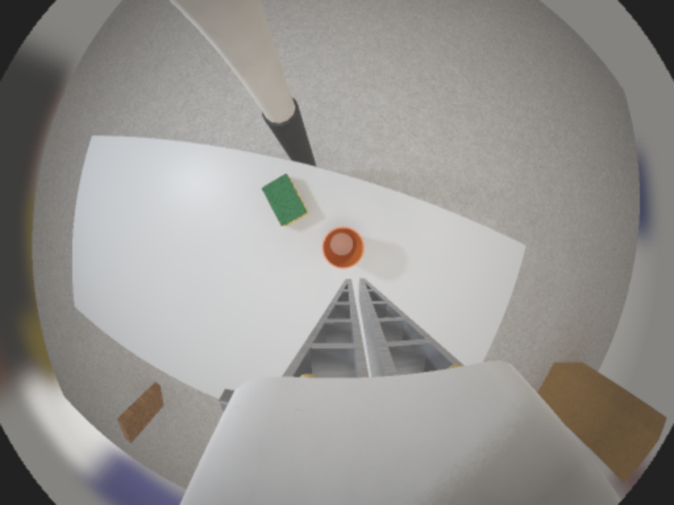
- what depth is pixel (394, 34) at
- 1201 mm.
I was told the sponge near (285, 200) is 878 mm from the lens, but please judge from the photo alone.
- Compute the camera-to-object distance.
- 483 mm.
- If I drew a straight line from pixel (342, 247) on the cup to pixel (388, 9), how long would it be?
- 2137 mm.
